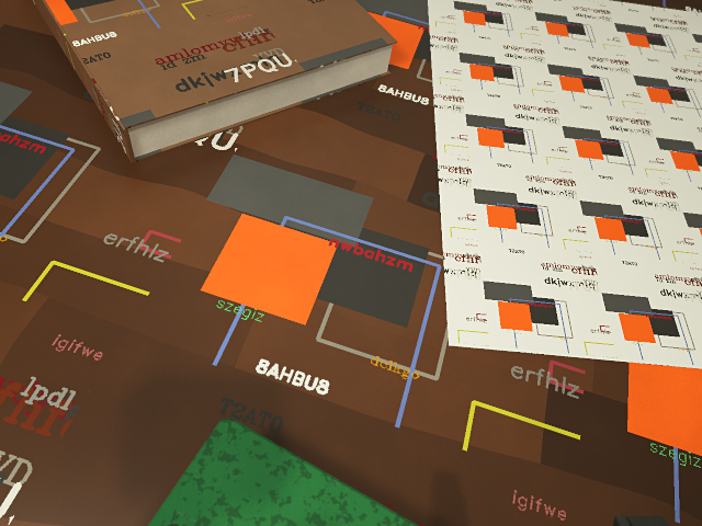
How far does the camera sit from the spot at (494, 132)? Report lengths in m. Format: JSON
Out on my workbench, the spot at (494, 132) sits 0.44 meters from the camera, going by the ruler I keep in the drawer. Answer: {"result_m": 0.44}
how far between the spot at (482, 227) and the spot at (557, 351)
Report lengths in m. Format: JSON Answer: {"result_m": 0.093}
